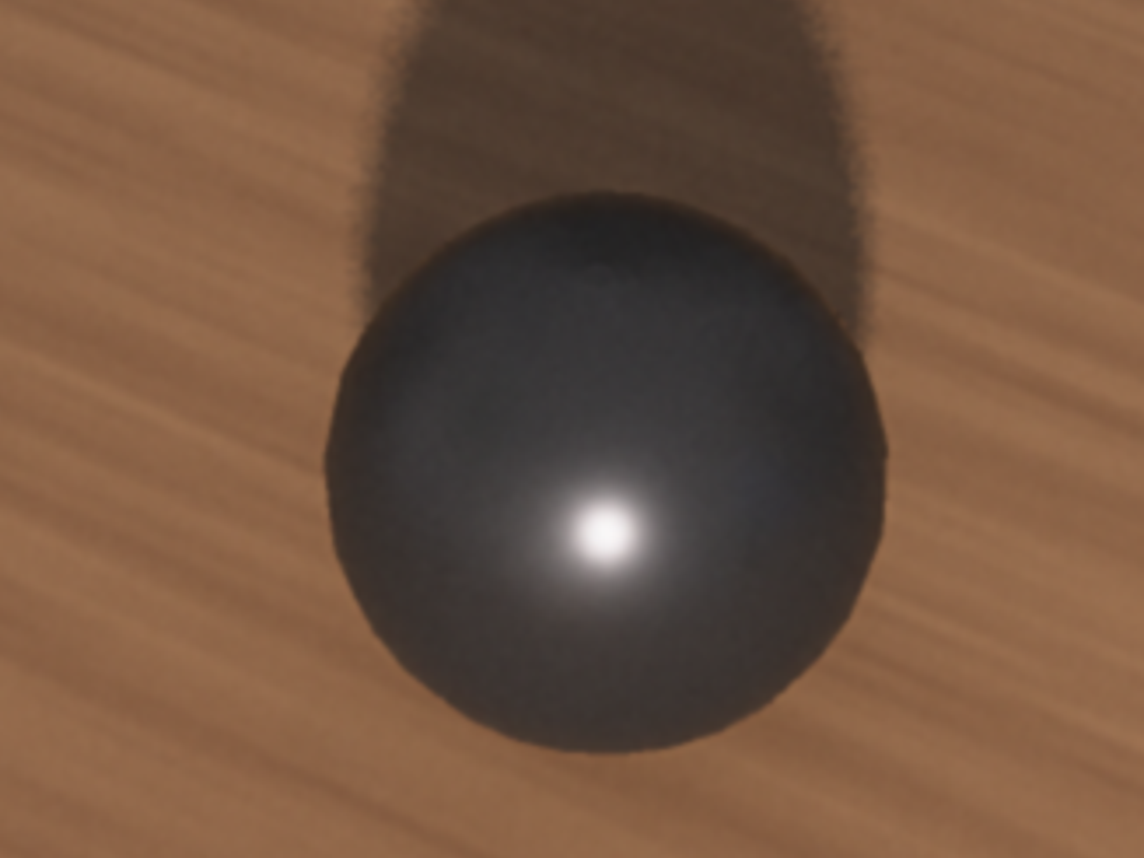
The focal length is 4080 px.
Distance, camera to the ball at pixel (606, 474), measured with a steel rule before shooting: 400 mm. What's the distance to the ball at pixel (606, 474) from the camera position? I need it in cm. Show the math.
Distance ≈ 40.0 cm (your figure)
There's nothing to calculate: the depth is 40.0 cm.
